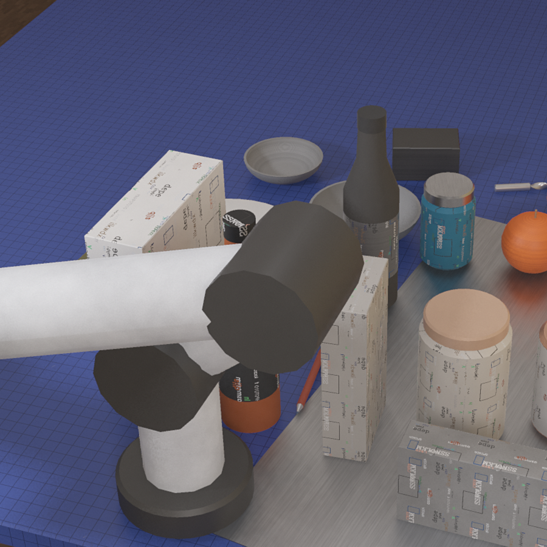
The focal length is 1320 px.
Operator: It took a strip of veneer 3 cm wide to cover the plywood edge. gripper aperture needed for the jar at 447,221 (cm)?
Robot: 6
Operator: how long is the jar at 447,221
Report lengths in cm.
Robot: 11
